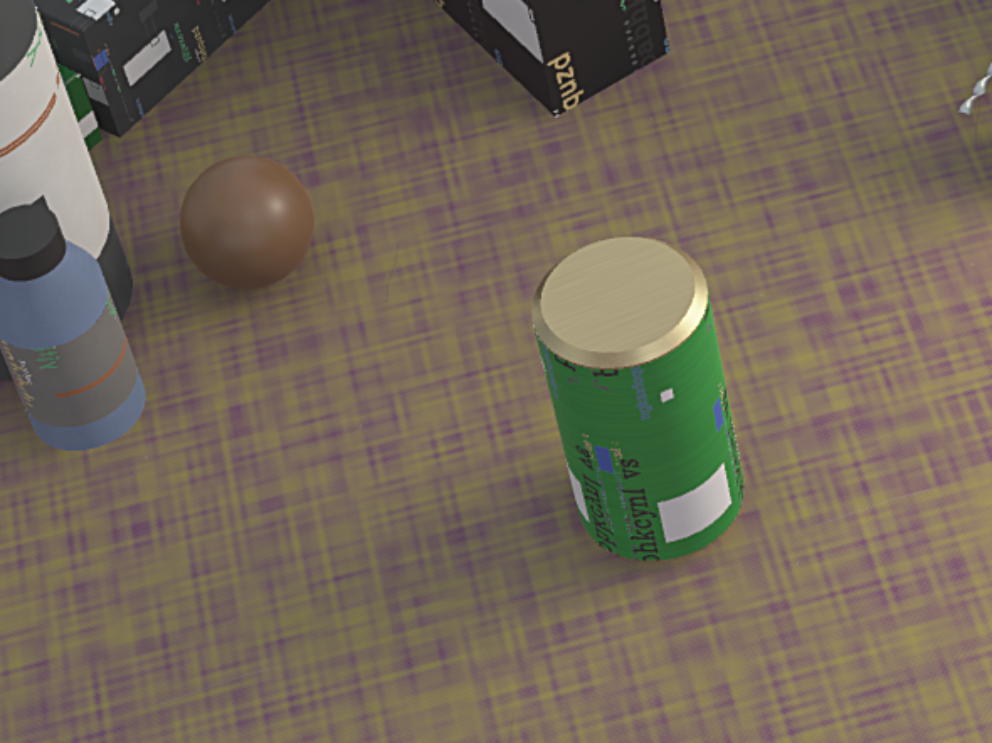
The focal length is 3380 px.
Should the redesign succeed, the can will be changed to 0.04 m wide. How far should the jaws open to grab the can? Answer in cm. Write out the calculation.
Distance from the camera ≈ 126.6 cm
Edge pixels: (555, 416), (723, 383)
Apparent size = √((723 - 555)² + (416 - 383)²) = 171 px
Real size = distance from the camera × apparent size / focal length = 126.6 × 171 / 3380 = 6.4 cm
